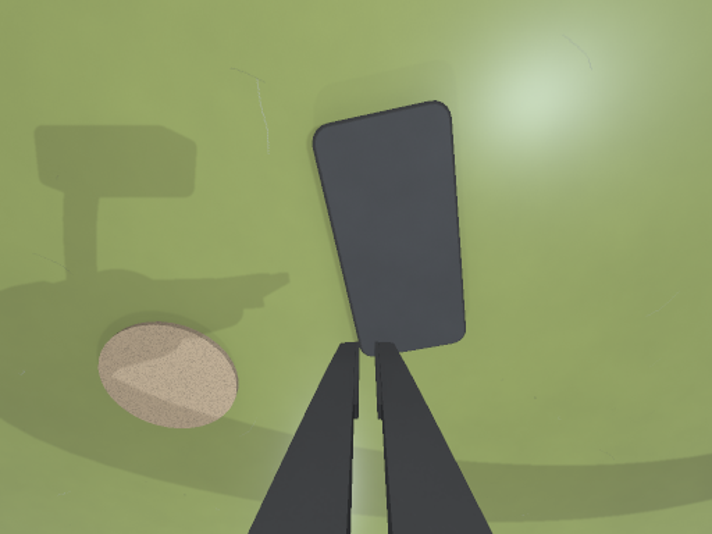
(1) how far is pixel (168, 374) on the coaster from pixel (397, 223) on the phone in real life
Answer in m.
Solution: 0.194 m
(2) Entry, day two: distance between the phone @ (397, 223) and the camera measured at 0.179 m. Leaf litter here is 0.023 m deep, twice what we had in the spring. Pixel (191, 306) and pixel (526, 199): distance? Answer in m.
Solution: 0.222 m
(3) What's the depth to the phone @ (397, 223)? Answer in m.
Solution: 0.179 m
